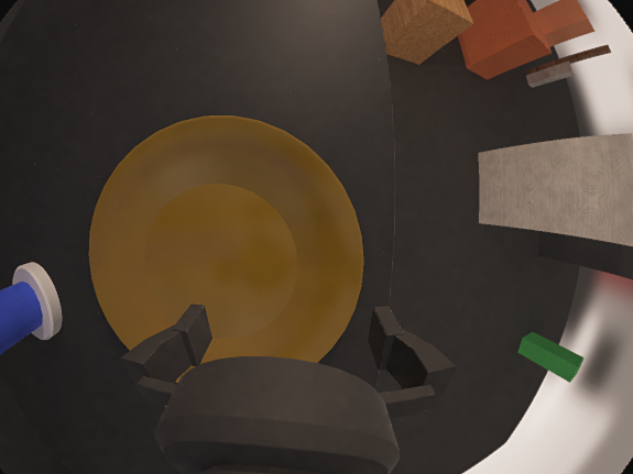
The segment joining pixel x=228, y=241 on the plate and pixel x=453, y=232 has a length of 140.8 cm.
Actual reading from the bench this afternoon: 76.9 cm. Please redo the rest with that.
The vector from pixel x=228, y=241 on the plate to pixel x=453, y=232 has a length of 76.9 cm.
